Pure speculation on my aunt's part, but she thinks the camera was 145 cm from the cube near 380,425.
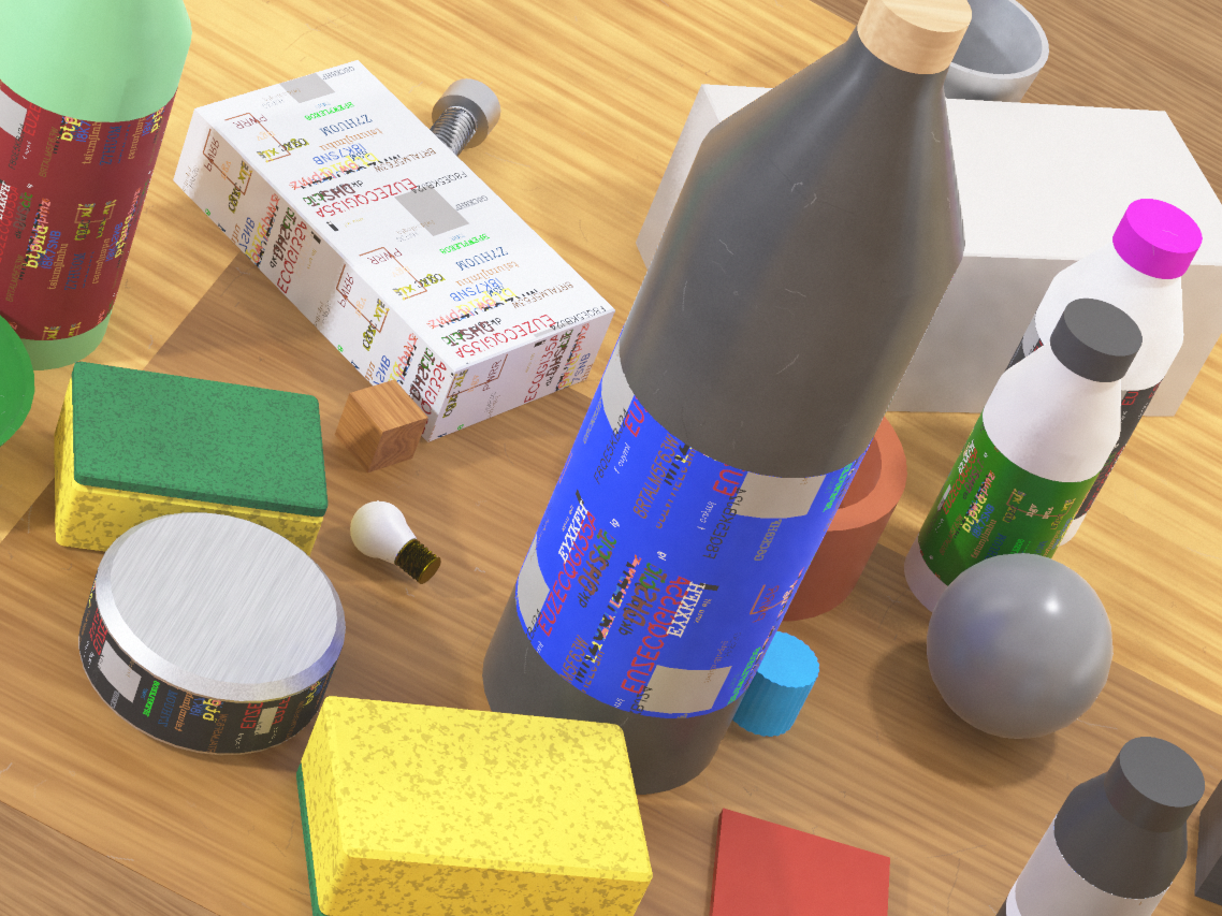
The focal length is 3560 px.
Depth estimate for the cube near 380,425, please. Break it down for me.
Real size ≈ 2.9 cm
Endpoints: (350, 451), (411, 398)
Size in pixels = sqrt((411 - 350)^2 + (451 - 398)^2) = 81 px
Depth = focal length * real size / size in pixels = 3560 * 2.9 / 81 = 127.5 cm
